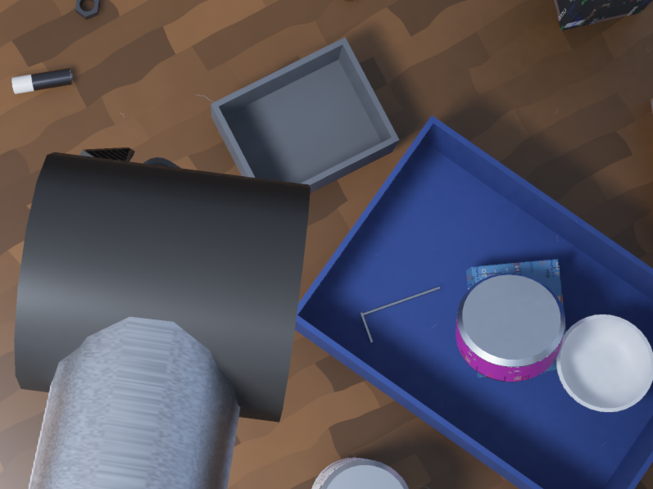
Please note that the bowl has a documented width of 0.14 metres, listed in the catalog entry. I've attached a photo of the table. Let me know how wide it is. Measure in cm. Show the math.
Actual size: about 14.0 cm (from the question)
There's nothing to calculate: the width is 14.0 cm.
